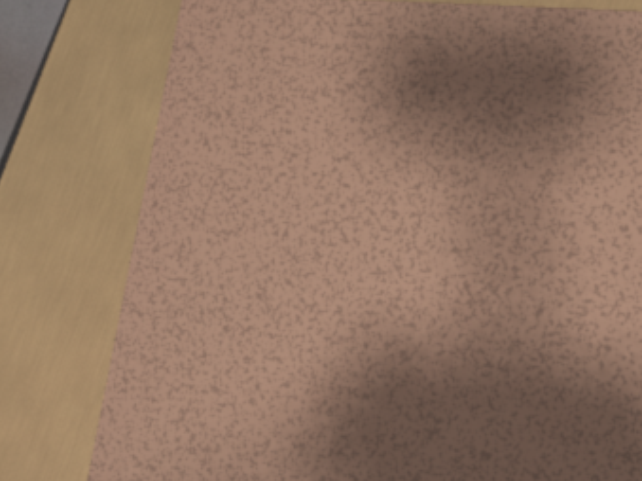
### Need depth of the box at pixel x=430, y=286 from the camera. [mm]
It's about 210 mm away.

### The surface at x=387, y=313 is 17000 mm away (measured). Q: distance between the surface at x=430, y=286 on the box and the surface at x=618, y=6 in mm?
Around 124 mm.

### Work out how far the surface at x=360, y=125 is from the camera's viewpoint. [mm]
Estimated at 231 mm.

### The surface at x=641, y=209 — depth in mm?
It's roughly 189 mm from the lens.

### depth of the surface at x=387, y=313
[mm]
About 213 mm, going by the photo. Is 17000 mm a typo?

